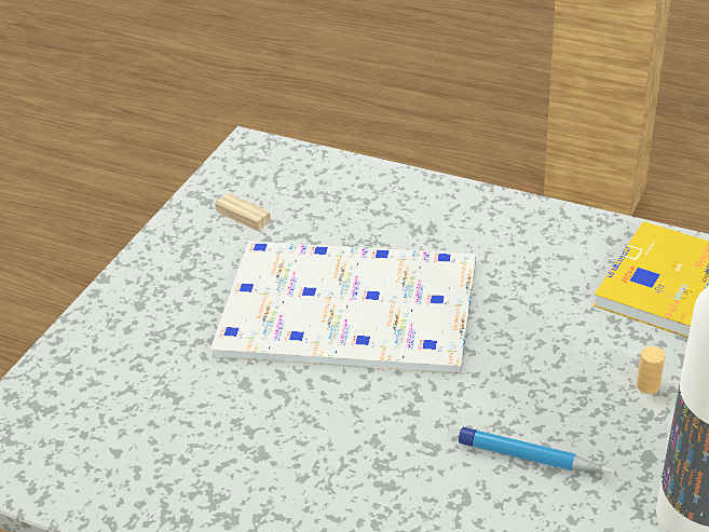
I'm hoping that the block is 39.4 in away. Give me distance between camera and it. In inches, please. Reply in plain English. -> Looks like 51.1 in.
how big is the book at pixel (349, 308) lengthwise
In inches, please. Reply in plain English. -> Roughly 9.7 in at its longest.
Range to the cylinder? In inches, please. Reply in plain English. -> The cylinder sits about 42.4 in away.
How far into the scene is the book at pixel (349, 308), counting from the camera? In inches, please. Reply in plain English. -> It's roughly 46.5 in from the lens.
